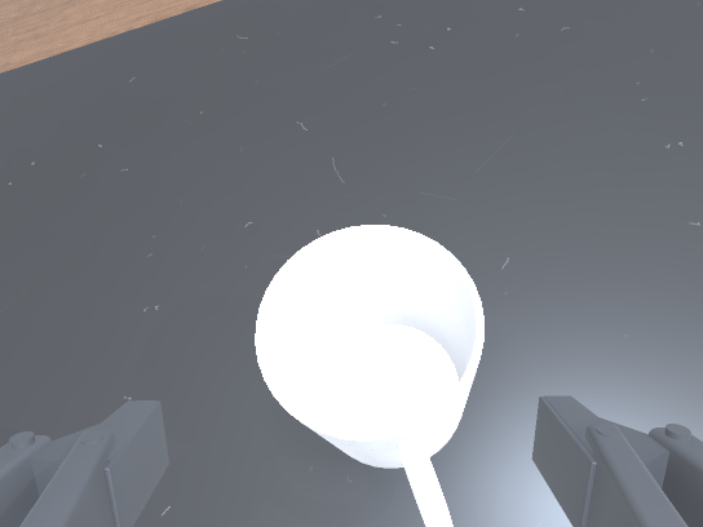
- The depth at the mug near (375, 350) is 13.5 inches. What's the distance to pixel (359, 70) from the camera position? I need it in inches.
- 19.4 inches.
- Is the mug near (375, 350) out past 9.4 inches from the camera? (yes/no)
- Yes.
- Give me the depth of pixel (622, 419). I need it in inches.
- 11.8 inches.
